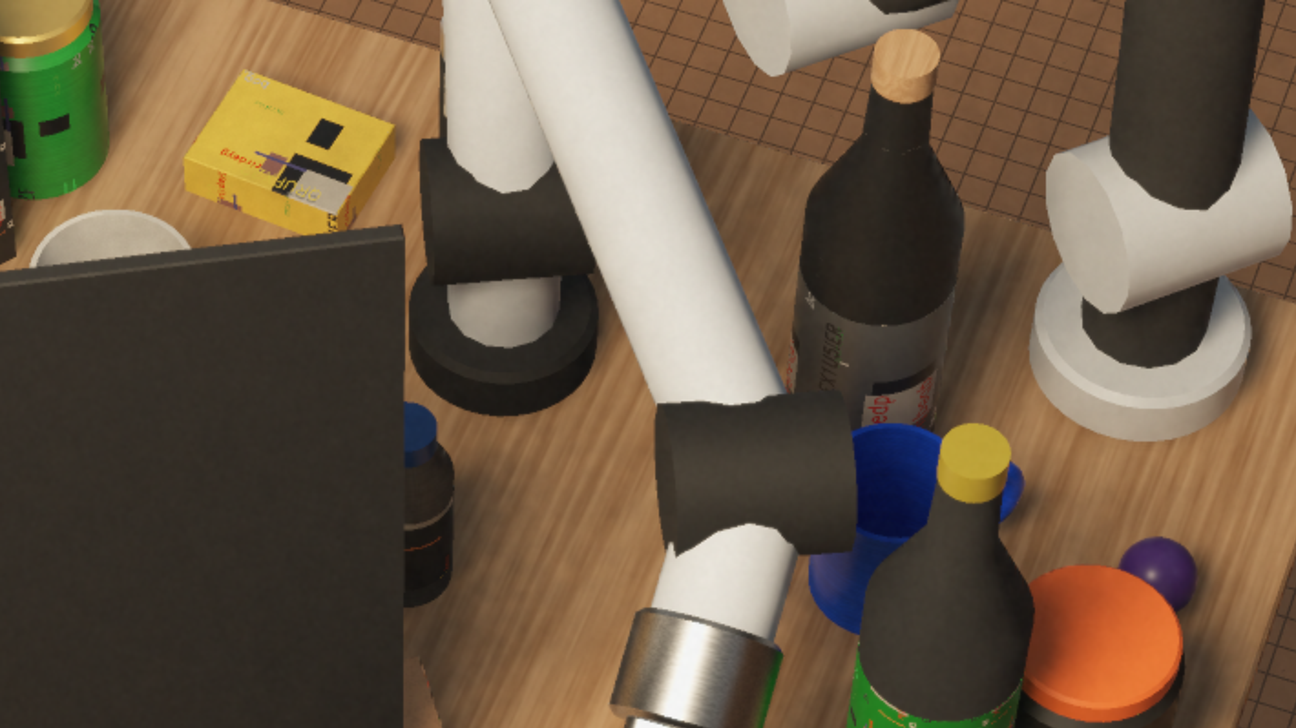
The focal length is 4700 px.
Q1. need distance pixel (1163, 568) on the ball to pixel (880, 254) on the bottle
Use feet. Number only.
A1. 0.7

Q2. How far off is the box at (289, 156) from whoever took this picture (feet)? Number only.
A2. 8.1

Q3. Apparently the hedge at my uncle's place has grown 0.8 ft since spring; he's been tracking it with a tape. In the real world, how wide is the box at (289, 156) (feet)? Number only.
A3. 0.3

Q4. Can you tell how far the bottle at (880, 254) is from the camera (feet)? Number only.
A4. 7.2

